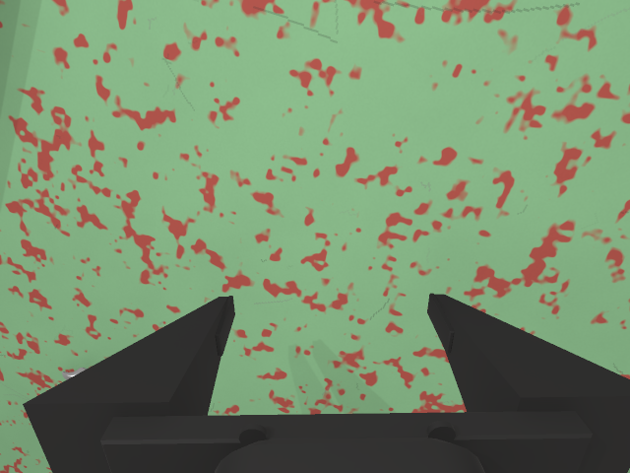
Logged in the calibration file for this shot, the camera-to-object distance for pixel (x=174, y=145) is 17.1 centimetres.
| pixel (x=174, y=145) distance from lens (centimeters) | 17.1 |
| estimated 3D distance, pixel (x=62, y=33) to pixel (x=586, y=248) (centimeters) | 24 |
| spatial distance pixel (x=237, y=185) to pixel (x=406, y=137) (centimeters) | 7.7 |
